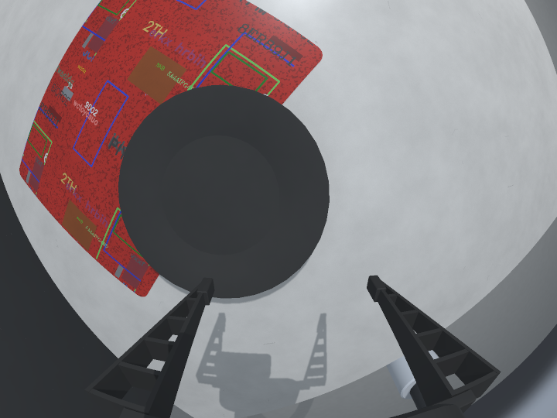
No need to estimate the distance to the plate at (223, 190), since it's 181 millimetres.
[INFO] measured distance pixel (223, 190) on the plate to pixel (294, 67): 109 millimetres
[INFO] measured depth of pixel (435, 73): 163 millimetres
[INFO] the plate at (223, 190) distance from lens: 181 millimetres
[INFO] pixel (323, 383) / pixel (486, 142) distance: 334 millimetres
